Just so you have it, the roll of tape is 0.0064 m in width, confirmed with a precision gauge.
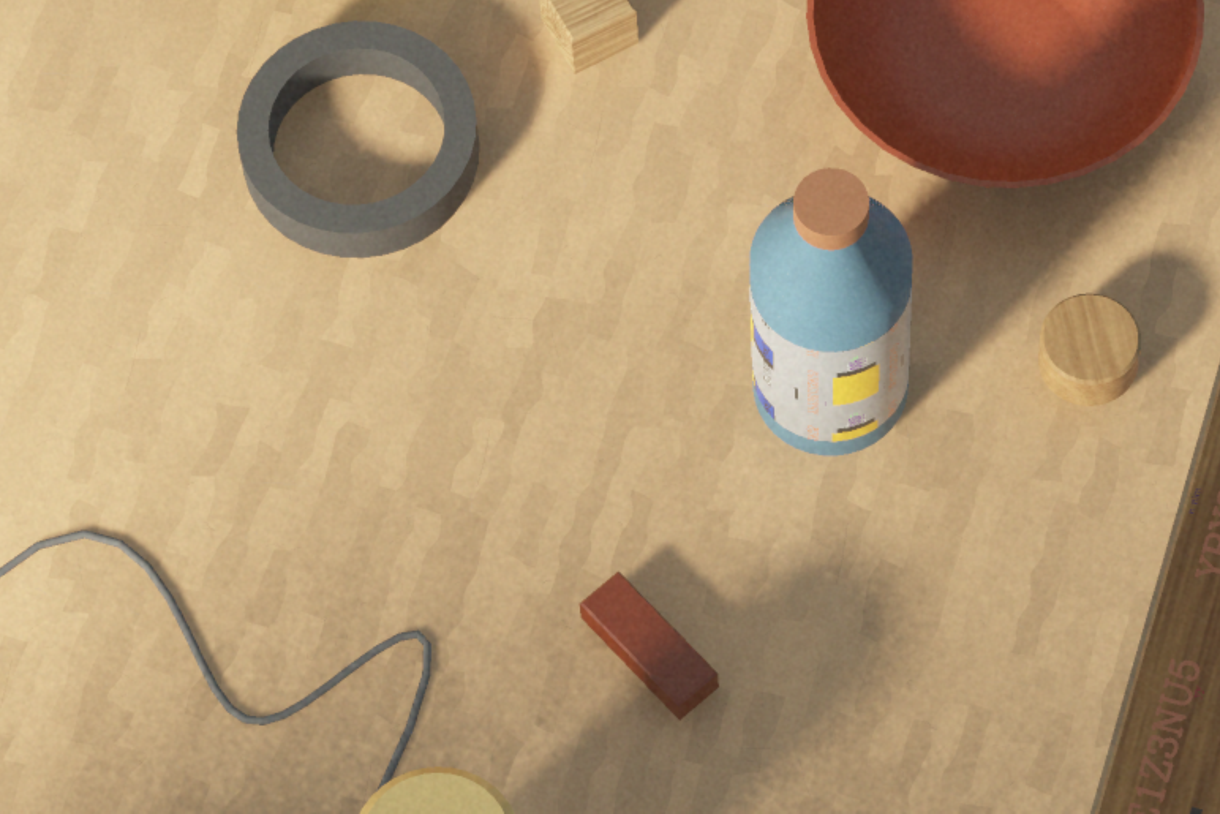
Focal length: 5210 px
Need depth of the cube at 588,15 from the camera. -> 2.3 m
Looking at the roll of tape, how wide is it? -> 0.0064 m can't be right. It looks like about 0.1 m.
